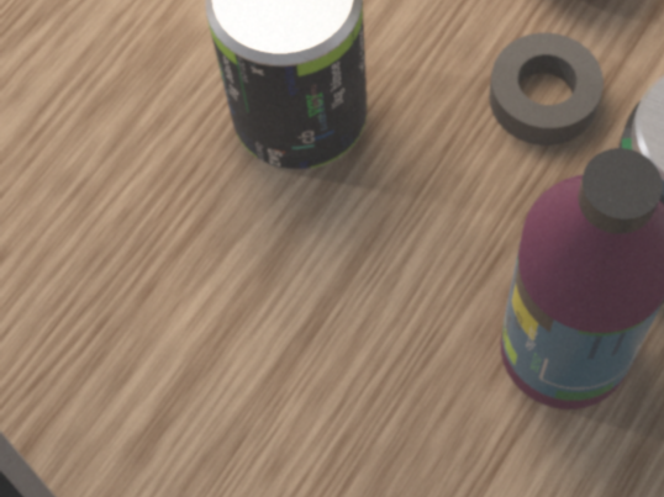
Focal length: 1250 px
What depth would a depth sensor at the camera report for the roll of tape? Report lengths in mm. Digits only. 683
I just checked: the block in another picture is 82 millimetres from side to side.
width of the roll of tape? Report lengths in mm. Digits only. 59
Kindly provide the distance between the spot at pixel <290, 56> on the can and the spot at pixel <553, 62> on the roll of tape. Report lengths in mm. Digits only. 175
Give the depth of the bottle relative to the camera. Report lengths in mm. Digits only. 493
